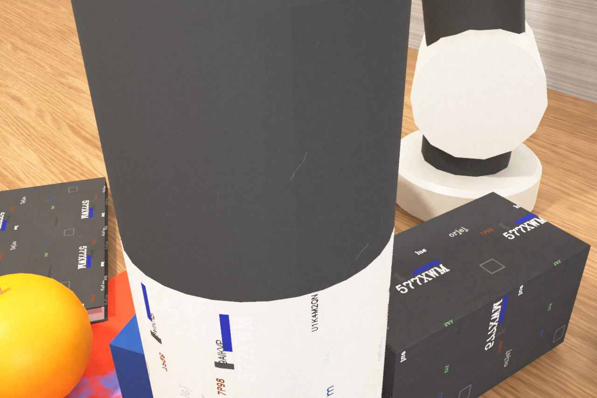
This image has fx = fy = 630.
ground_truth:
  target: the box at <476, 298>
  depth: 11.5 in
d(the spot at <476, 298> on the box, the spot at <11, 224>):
13.2 in.
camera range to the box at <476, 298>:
11.5 in.
